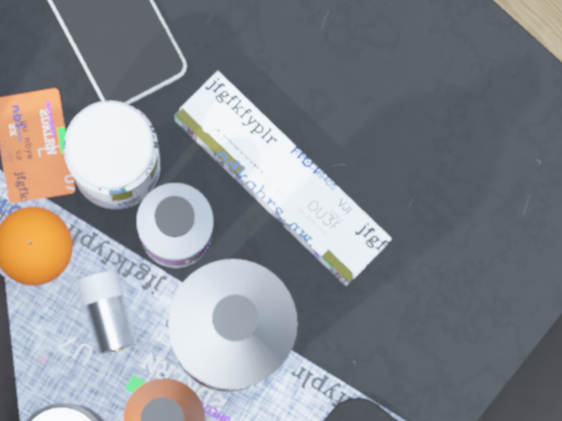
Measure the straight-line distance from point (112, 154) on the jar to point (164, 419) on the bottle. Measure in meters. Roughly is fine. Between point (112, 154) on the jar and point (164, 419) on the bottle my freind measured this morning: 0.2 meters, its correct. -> 0.2
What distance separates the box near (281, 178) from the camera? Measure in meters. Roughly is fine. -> 1.4
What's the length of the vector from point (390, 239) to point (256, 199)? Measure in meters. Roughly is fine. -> 0.1
